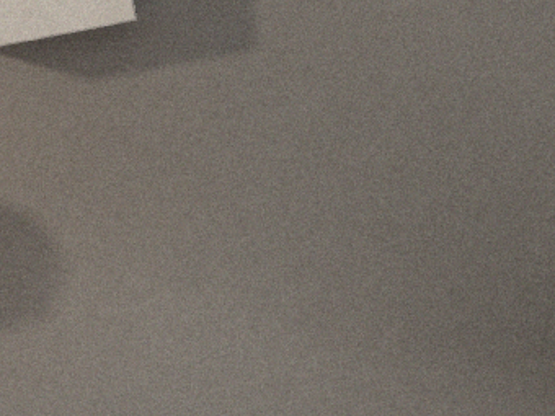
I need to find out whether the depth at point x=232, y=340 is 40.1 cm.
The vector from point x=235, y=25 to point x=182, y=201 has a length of 9.8 cm.
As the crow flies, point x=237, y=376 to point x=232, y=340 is 2.4 cm.
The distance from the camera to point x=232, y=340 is 43.8 cm.
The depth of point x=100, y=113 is 38.7 cm.
